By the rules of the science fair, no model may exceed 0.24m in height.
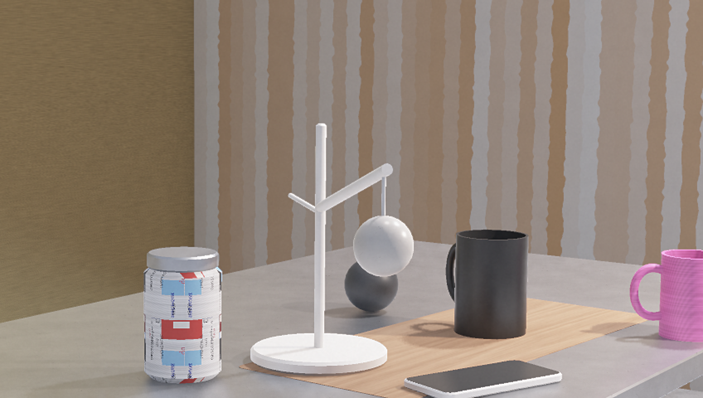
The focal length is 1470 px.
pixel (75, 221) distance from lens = 5.3m.
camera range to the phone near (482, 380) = 1.4m.
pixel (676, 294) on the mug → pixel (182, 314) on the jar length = 0.6m.
